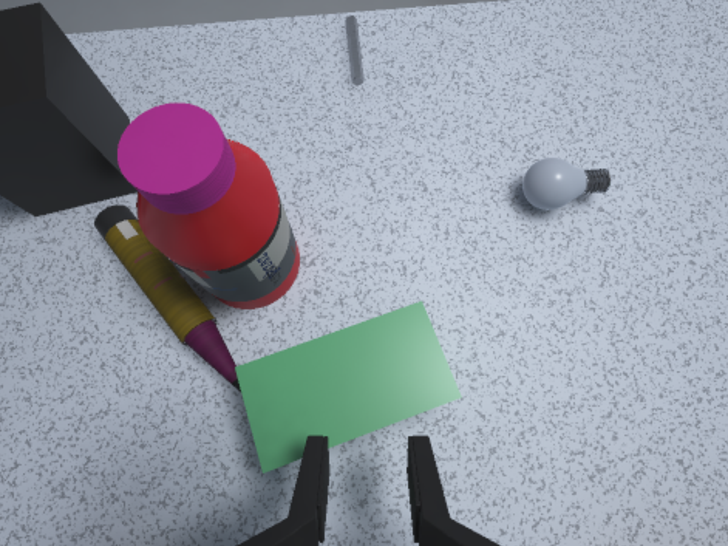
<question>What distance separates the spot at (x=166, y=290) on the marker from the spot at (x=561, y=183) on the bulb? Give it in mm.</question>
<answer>My estimate is 185 millimetres.</answer>
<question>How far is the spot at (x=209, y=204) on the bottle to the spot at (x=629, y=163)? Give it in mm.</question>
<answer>That's roughly 217 millimetres.</answer>
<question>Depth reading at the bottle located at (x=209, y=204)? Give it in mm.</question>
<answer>I'd say 136 millimetres.</answer>
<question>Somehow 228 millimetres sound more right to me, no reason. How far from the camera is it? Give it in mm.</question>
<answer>Depth: 136 millimetres.</answer>
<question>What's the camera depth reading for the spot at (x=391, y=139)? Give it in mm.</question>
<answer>About 244 millimetres from the camera.</answer>
